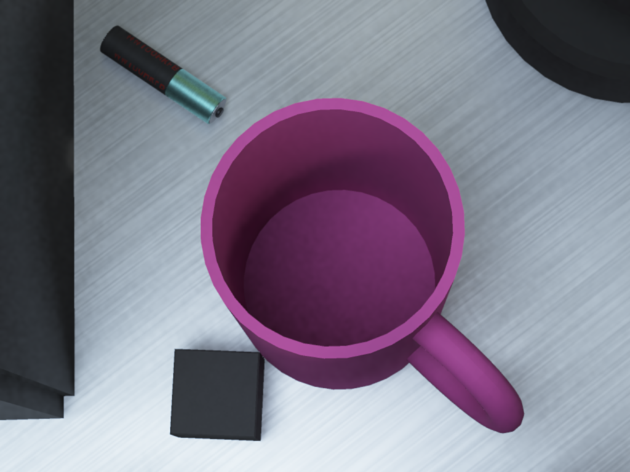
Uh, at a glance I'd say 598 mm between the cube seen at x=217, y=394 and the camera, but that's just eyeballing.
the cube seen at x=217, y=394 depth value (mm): 499
